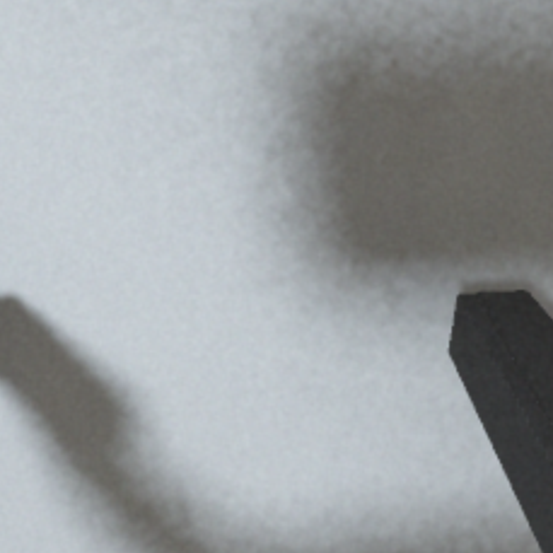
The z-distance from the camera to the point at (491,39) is 8.4cm.
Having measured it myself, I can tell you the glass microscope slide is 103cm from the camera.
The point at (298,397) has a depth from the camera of 11.4cm.
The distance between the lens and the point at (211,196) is 9.2cm.
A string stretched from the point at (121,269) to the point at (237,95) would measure 3.1cm.
